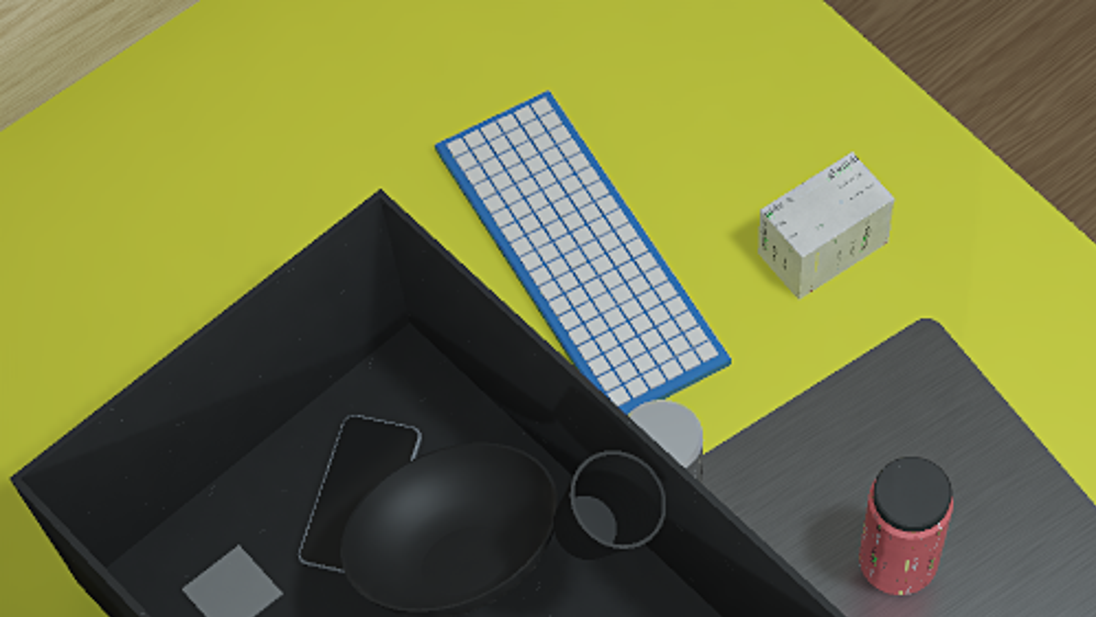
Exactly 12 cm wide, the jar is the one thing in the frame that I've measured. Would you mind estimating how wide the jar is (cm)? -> 12 cm
